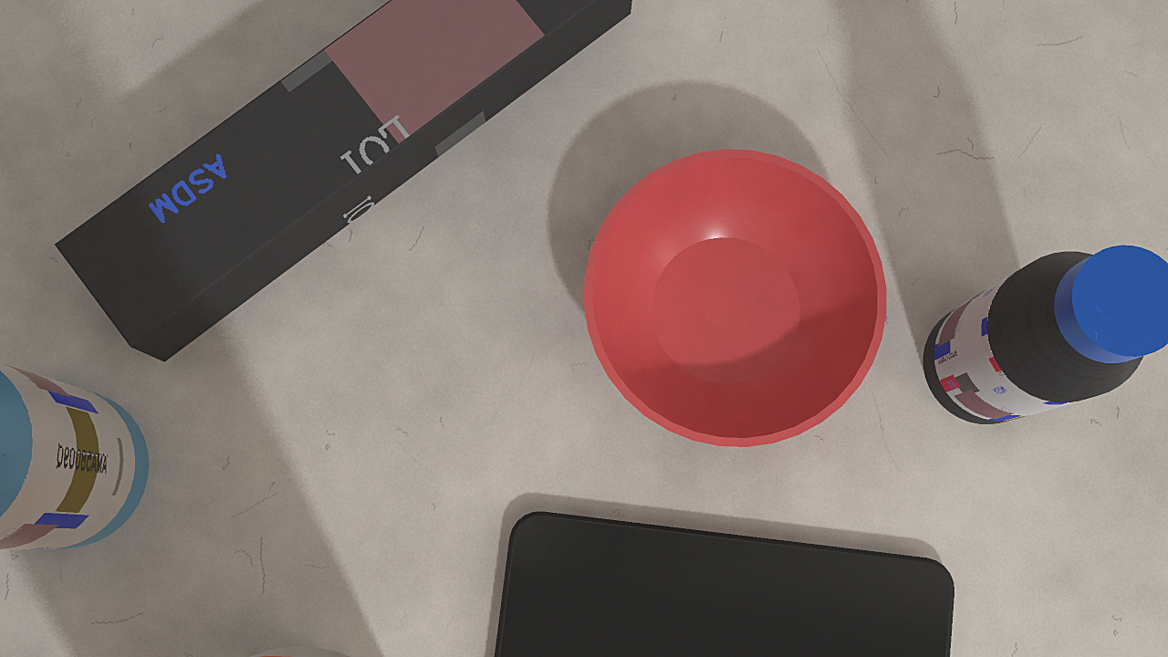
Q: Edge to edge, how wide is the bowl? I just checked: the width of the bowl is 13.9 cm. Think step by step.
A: Real span = 13.9 cm, as given
No estimate is needed, so the answer is 13.9 cm.
